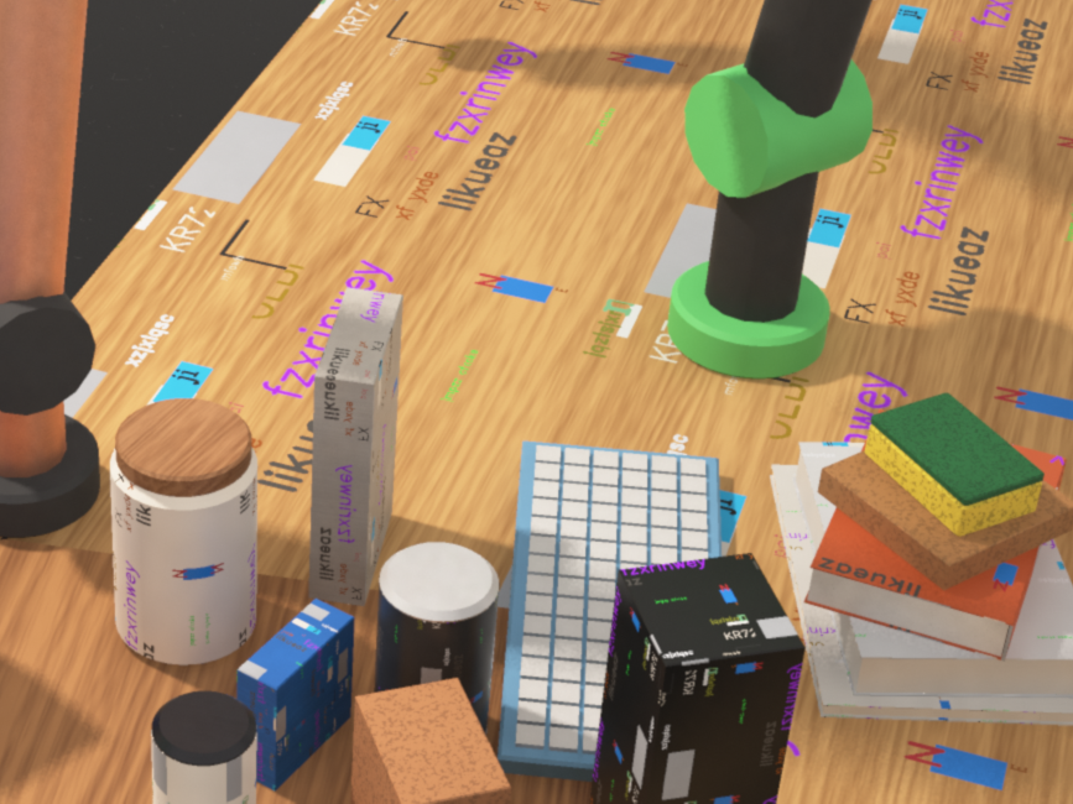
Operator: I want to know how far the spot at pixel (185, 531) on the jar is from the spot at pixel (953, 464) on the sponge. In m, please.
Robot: 0.46 metres
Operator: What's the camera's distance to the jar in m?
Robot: 1.37 metres
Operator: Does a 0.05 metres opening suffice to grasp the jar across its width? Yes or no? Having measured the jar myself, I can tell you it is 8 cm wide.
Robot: no
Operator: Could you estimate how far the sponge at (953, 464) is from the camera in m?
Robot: 1.36 metres
